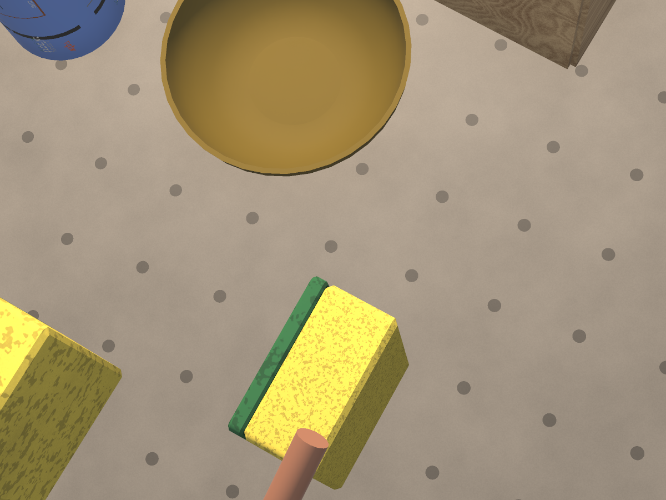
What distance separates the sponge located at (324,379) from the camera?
Roughly 430 mm.
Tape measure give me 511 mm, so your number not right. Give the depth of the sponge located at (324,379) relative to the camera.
That's 511 mm.
